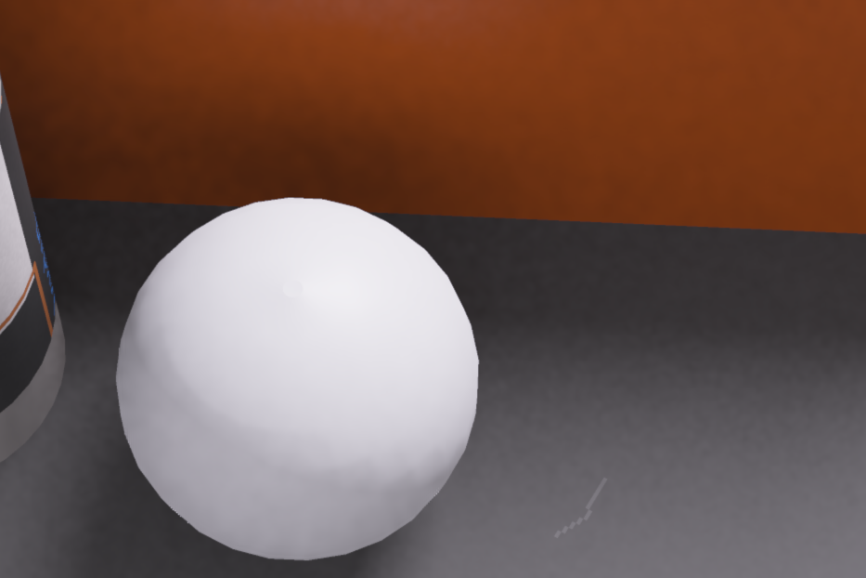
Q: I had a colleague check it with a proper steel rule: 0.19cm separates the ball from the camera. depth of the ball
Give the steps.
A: 0.19cm can't be right, so I'll go by the picture.
Real size ≈ 5.5 cm
Edge pixels: (170, 506), (425, 251)
Size in the image = sqrt((425 - 170)^2 + (506 - 251)^2) = 361 px
Focal length ≈ 2280 px
Distance = focal length * real size / size in the image = 2280 * 5.5 / 361 = 34.7 cm
